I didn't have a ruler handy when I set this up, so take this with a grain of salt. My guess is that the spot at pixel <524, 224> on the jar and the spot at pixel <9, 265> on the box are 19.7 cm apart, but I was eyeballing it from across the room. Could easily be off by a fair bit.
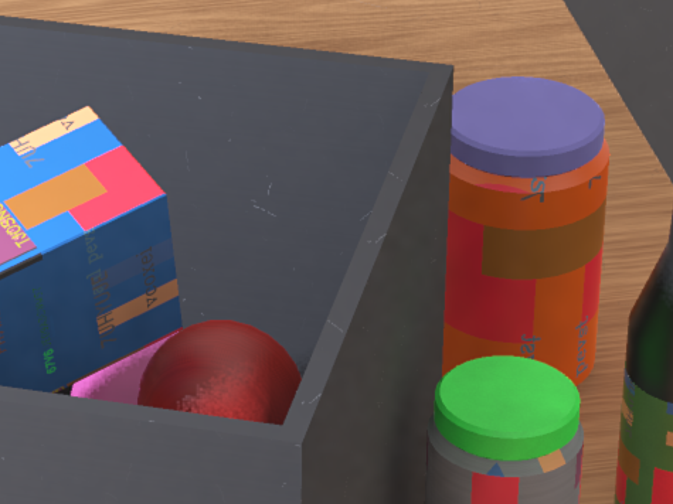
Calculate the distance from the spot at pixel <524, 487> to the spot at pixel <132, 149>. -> roughly 25.4 cm
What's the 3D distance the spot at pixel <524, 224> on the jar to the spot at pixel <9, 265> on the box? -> roughly 35.2 cm
